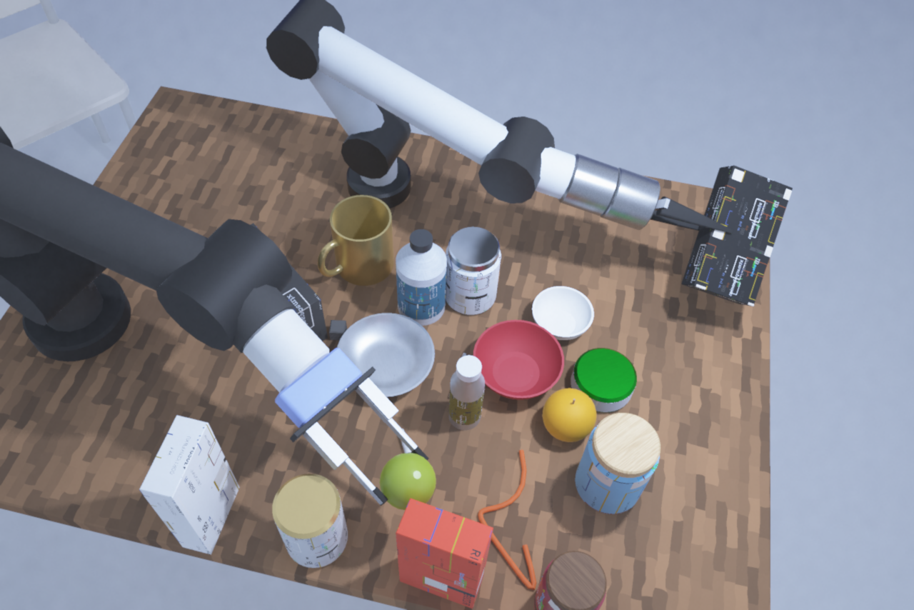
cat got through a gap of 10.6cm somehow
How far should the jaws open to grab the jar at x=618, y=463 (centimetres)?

Around 7.9 centimeters across.

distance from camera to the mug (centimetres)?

That's 111.4 centimeters.

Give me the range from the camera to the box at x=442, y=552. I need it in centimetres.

It's 79.1 centimeters away.

